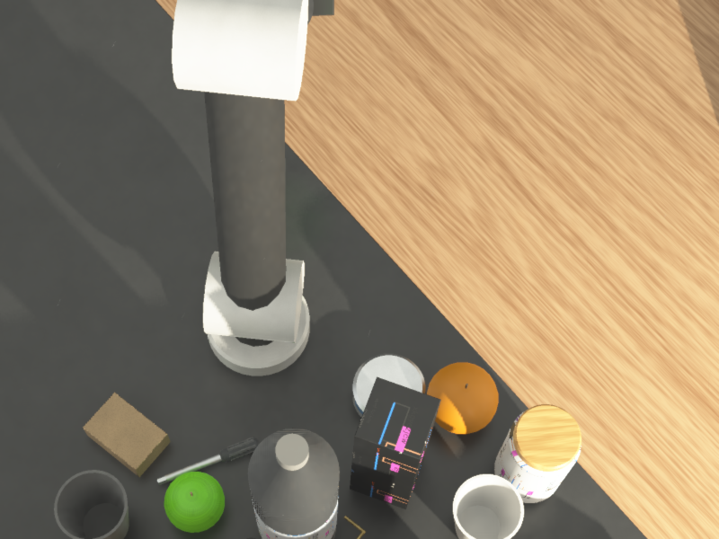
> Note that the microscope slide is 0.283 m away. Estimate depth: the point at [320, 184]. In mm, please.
1561 millimetres
